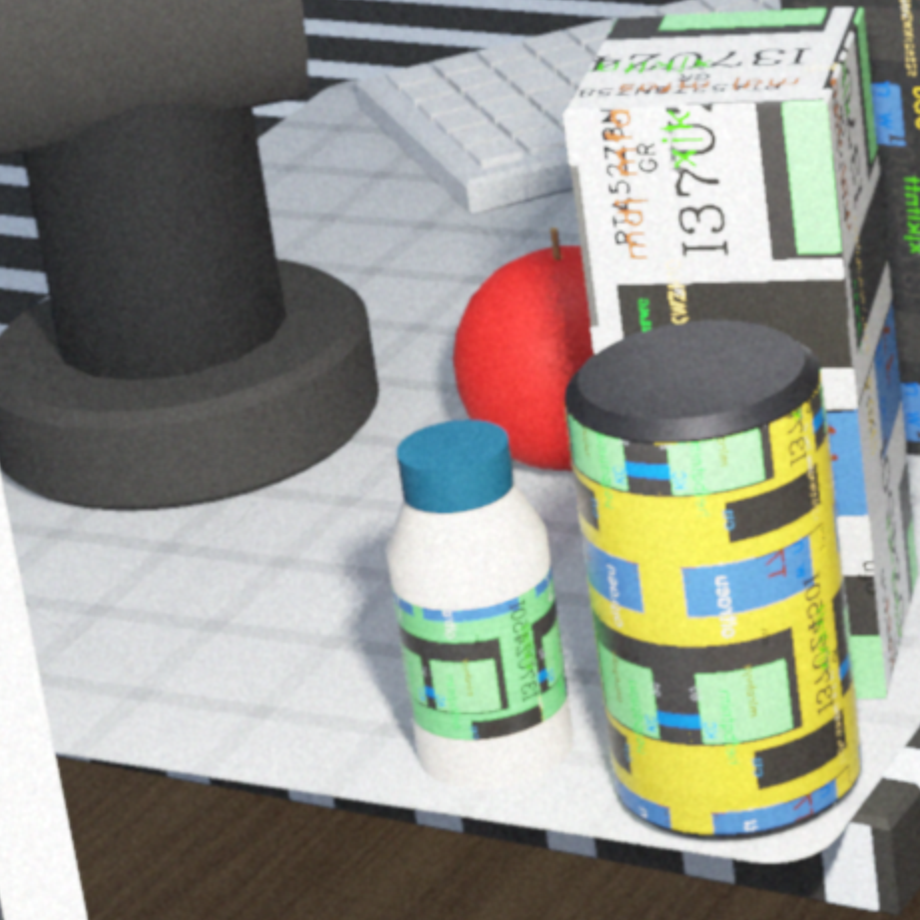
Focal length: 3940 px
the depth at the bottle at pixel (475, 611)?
1.039 m or so.
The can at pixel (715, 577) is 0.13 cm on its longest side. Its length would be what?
About 0.134 m, going by the photo. Is 0.13 cm a typo?
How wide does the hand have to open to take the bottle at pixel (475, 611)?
Around 0.042 m, I'd say.
